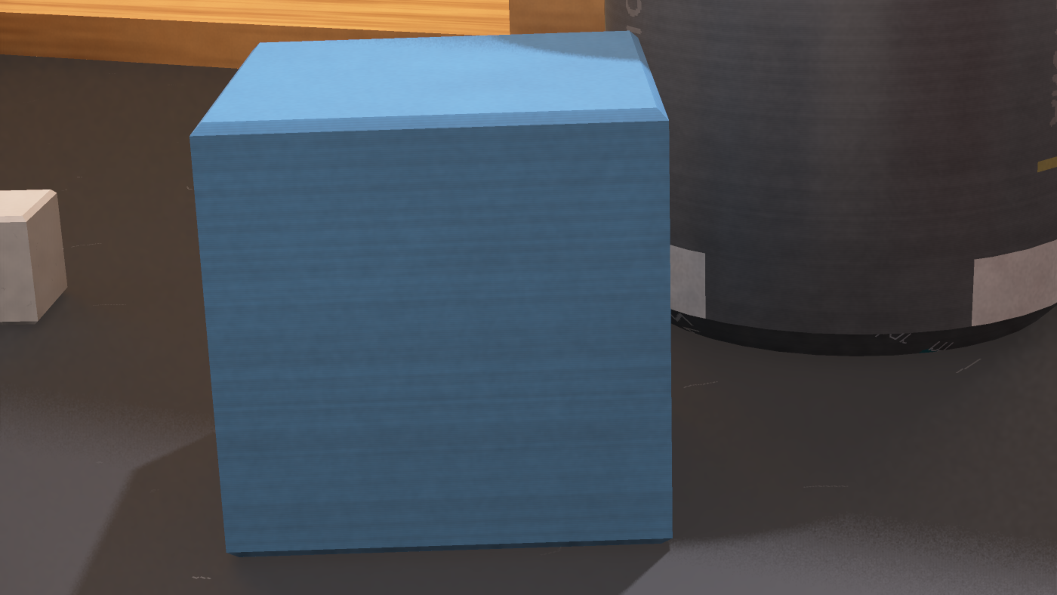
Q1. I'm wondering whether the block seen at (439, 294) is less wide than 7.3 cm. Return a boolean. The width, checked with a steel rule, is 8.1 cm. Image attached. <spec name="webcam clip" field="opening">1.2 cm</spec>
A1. false

